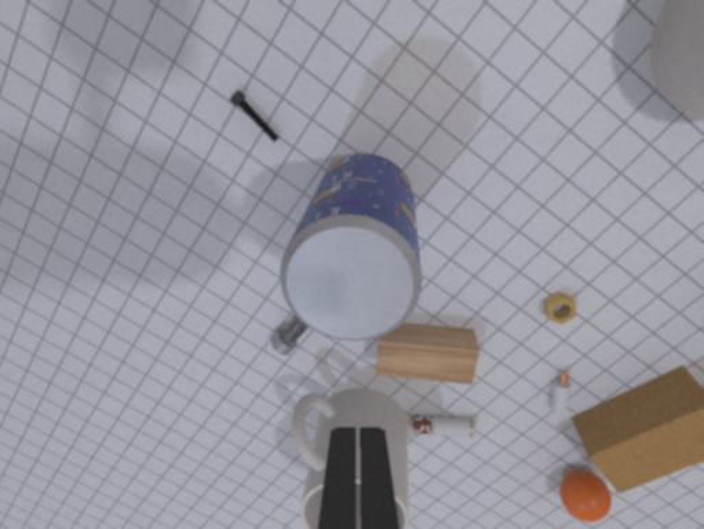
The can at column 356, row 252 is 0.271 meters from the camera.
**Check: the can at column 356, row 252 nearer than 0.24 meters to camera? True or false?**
false

